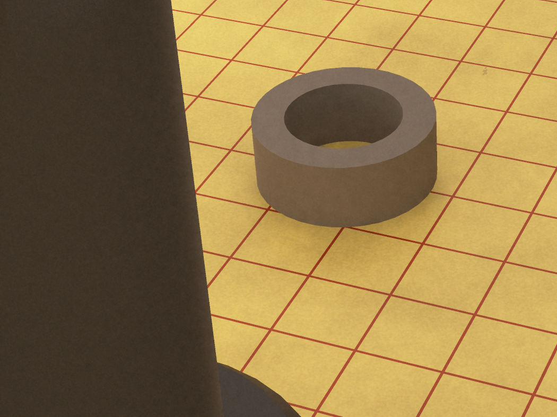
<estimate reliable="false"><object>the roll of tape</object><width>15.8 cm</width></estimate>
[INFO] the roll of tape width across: 4.8 cm
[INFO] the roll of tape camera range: 41.3 cm
